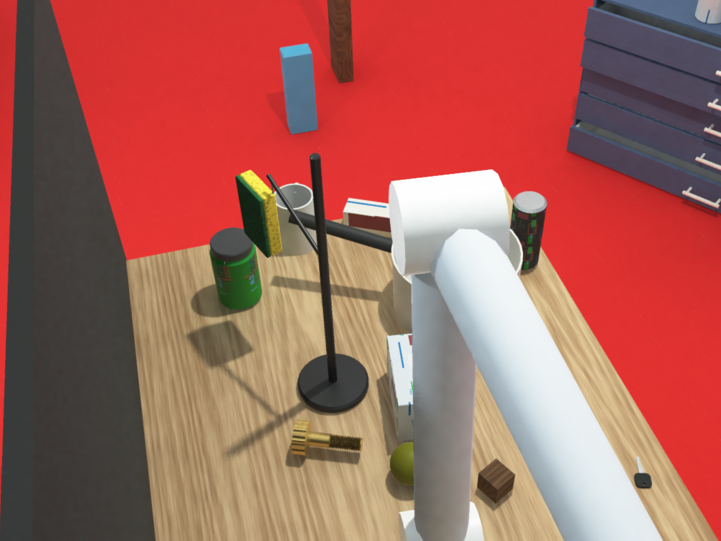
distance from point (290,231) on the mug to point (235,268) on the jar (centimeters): 15.4
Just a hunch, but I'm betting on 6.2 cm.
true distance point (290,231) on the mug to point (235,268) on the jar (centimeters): 15.4
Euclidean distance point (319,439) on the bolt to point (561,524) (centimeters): 62
